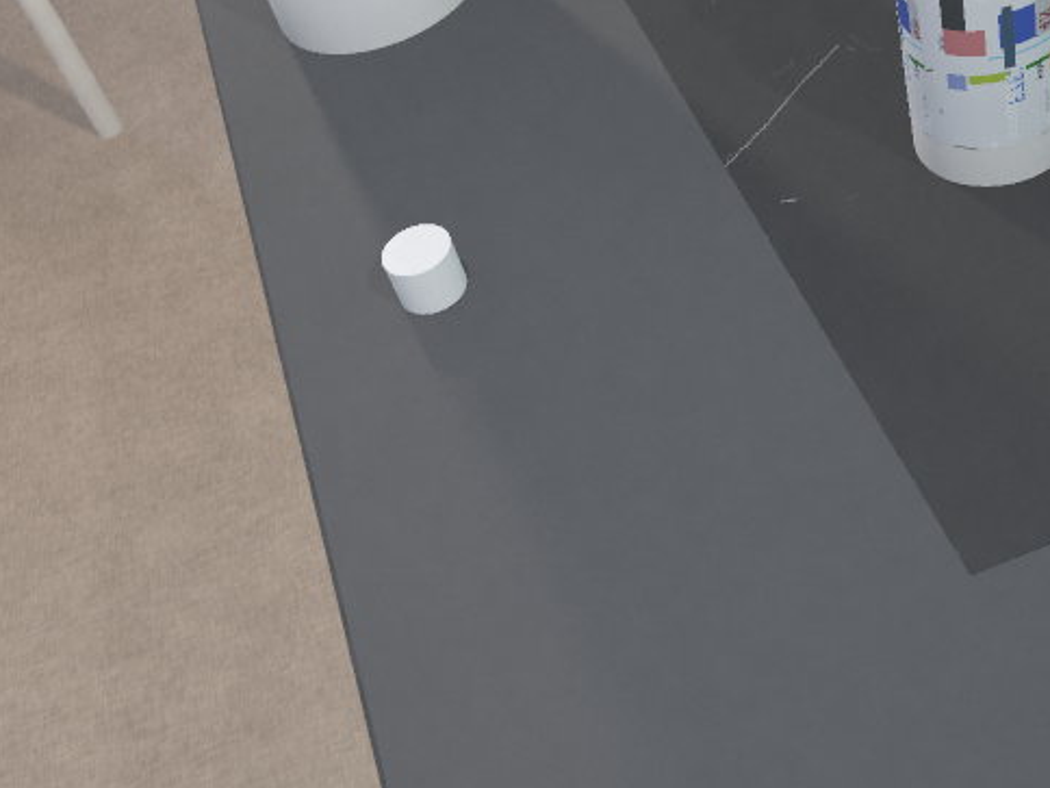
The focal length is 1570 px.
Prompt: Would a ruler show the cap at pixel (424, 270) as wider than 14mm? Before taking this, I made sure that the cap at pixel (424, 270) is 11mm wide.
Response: No

